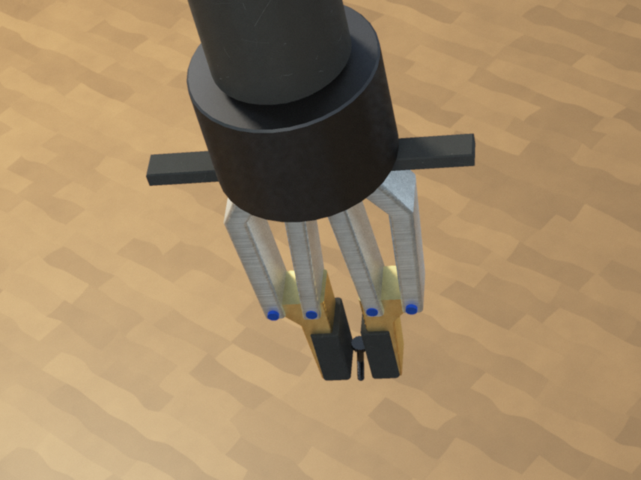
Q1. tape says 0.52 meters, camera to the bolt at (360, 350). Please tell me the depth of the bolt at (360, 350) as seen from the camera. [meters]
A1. 0.52

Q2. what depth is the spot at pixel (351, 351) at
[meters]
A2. 0.528

